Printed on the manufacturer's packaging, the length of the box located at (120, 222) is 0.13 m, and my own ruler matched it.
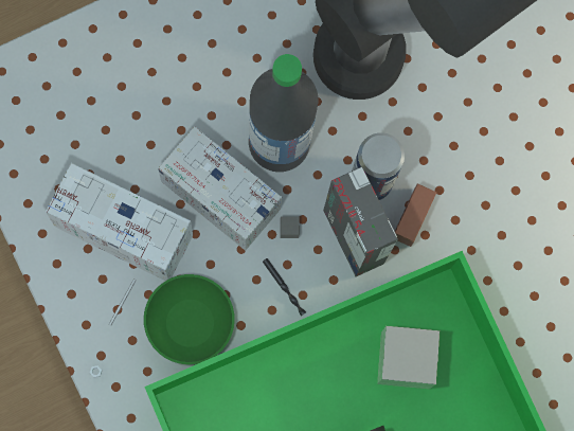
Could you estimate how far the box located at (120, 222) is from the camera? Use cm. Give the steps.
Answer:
Actual size = 13.0 cm, as given
Opposite edges: (56, 191), (183, 253)
Size in the image = sqrt((183 - 56)^2 + (253 - 191)^2) = 141 px
Focal length: about 1490 px
Distance = focal length * actual size / size in the image = 1490 * 13.0 / 141 = 137.4 cm
